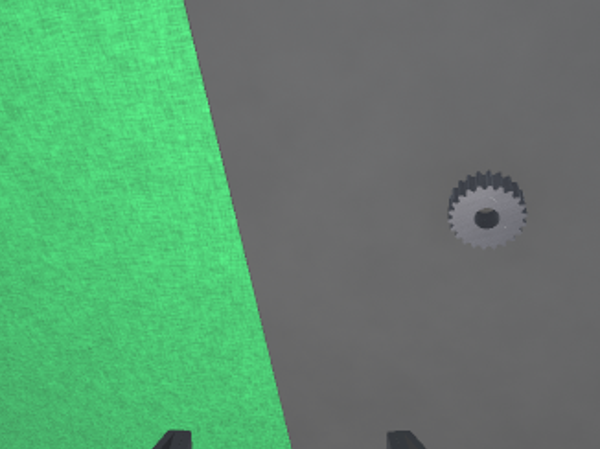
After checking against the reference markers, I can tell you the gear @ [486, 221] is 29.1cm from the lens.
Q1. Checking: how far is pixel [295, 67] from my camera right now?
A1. 28.2cm

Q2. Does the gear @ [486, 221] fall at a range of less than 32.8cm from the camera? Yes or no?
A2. Yes

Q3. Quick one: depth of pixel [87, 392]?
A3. 156.3cm

